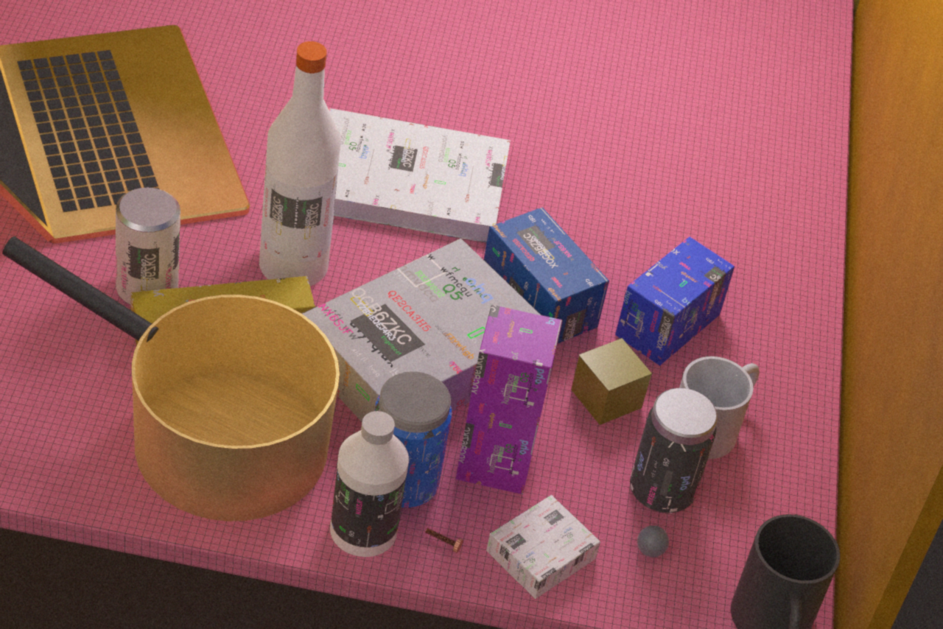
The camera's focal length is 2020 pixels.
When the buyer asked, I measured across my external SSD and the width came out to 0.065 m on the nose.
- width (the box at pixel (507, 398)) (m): 0.07
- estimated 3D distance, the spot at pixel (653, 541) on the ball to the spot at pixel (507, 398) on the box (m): 0.21
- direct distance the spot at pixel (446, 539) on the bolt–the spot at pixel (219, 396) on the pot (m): 0.29
